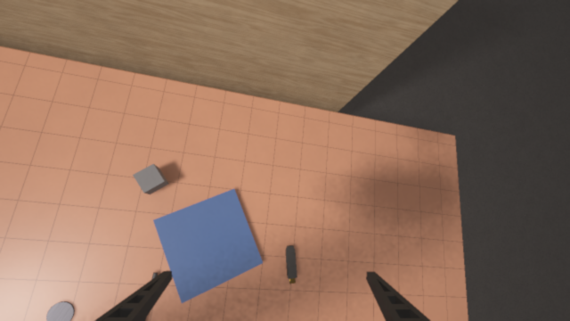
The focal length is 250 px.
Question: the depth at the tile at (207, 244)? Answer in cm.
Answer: 31.8

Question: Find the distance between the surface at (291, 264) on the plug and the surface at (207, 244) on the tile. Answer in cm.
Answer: 11.5

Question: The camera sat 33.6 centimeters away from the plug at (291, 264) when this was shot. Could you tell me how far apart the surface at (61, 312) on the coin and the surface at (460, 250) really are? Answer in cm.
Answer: 55.7

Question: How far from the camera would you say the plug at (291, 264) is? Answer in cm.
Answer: 33.6

